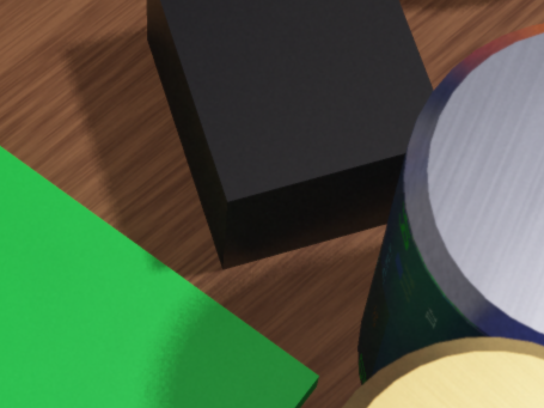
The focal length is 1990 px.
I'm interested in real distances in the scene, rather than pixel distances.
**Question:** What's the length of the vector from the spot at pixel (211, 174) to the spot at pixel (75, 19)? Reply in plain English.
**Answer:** Roughly 7.4 cm.

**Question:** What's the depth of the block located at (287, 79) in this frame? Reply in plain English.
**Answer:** About 45.9 cm from the camera.

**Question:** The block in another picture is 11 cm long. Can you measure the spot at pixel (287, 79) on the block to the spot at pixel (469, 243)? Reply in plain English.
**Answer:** Estimated: 10 cm.

